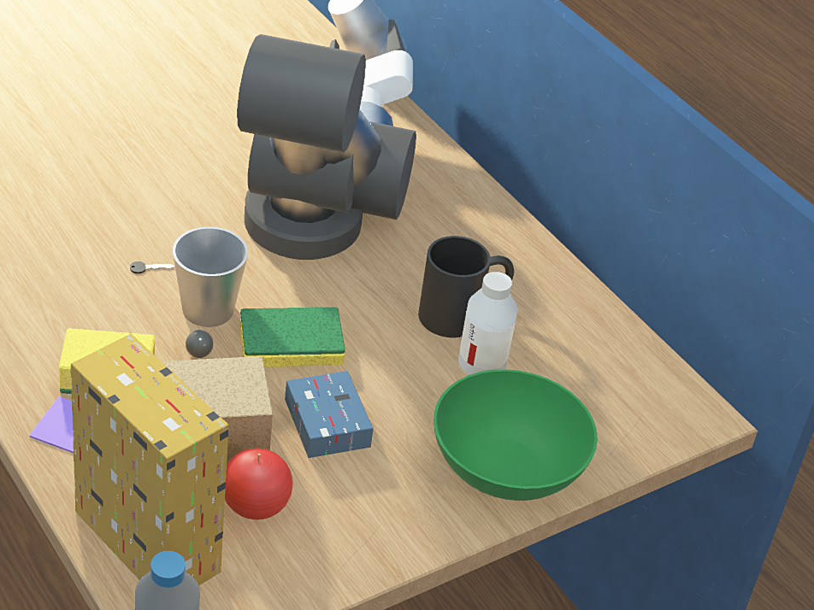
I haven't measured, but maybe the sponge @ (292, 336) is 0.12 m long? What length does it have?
approx. 0.11 m
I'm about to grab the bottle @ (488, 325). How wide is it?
approx. 0.05 m
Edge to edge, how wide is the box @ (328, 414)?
approx. 0.07 m
